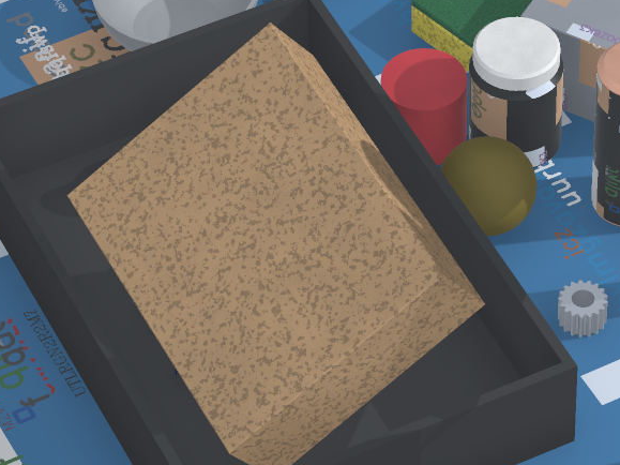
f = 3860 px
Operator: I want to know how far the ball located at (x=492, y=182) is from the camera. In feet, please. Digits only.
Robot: 8.3
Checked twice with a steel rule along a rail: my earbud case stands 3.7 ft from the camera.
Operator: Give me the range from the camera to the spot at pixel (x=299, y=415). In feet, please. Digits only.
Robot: 7.8
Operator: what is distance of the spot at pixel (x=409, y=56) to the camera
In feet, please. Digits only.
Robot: 8.6
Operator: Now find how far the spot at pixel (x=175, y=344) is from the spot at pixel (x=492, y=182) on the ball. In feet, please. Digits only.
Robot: 0.9
